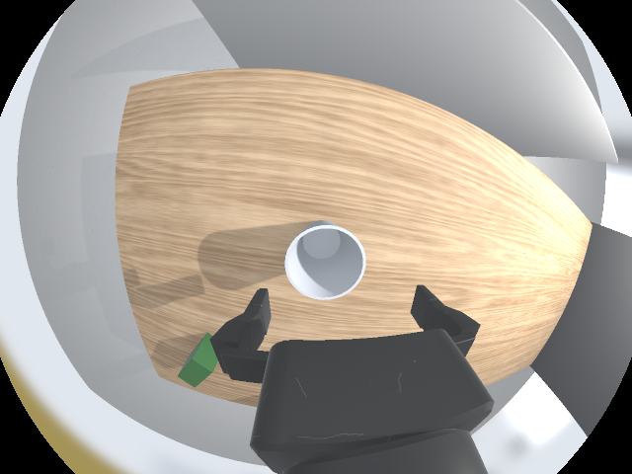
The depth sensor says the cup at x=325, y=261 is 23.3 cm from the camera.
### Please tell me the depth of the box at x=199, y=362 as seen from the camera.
The depth is 21.7 cm.

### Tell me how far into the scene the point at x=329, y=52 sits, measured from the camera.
41.2 cm.

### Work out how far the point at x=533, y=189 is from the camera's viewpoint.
The camera is 22.1 cm from the point at x=533, y=189.

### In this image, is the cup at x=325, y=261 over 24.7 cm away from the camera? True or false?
false

